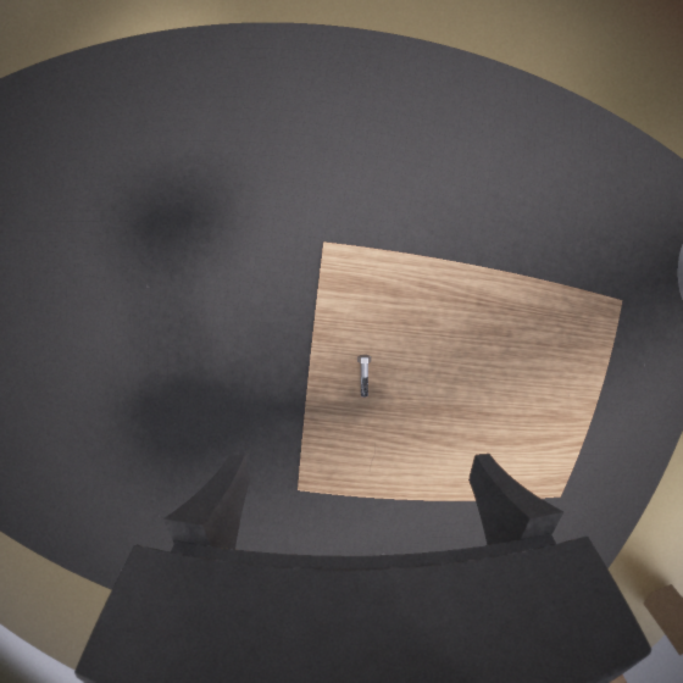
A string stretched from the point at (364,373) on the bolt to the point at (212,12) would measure 1332 mm.
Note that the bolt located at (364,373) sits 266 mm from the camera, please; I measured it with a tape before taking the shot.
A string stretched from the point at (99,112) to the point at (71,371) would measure 247 mm.
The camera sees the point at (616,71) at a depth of 798 mm.
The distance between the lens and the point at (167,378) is 278 mm.
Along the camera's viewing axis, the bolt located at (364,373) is 266 mm out.
